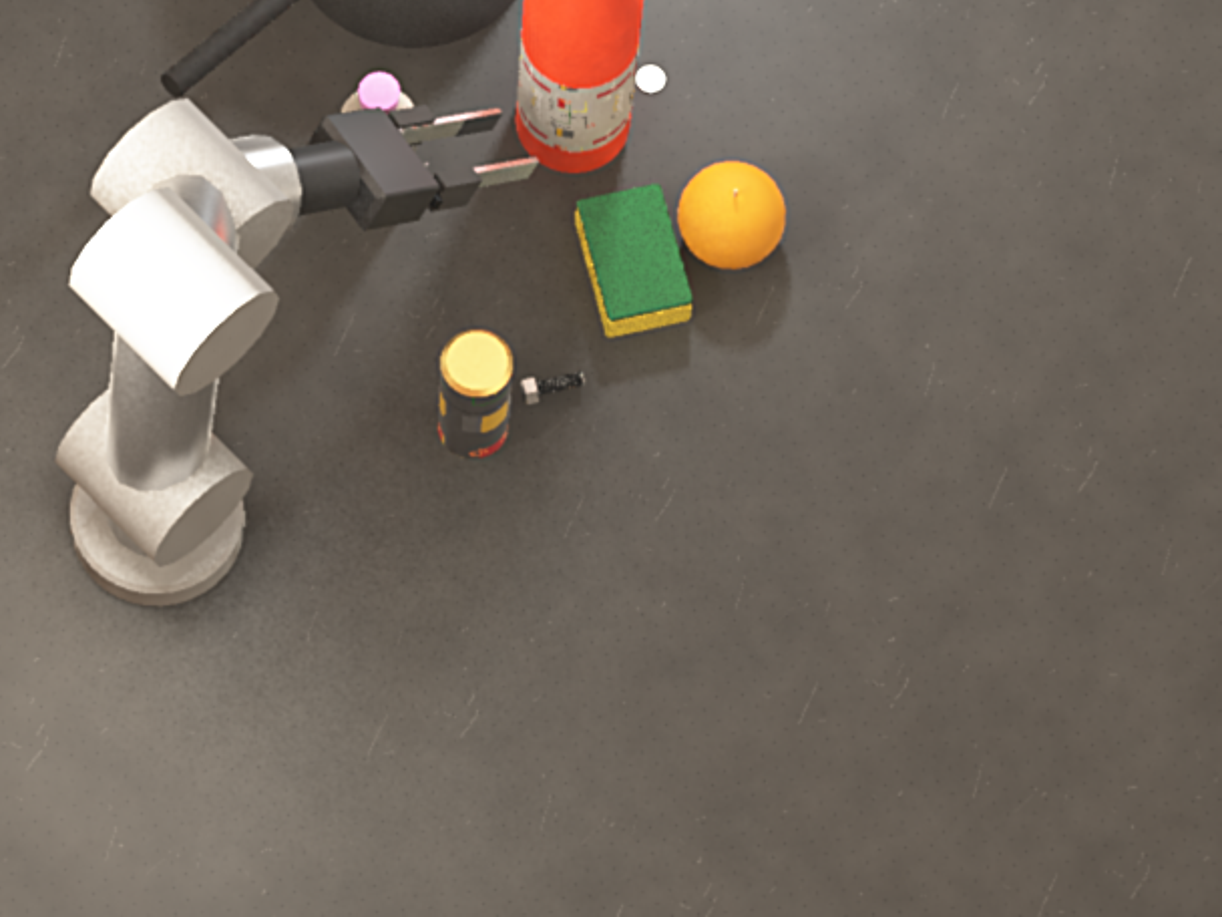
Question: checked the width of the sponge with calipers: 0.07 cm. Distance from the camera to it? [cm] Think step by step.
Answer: 0.07 cm can't be right, so I'll go by the picture.
Actual size ≈ 6.9 cm
Endpoints: (589, 272), (676, 248)
Size in pixels = sqrt((676 - 589)^2 + (272 - 248)^2) = 90 px
Focal length ≈ 6390 px
Depth = focal length * actual size / size in pixels = 6390 * 6.9 / 90 = 489.9 cm
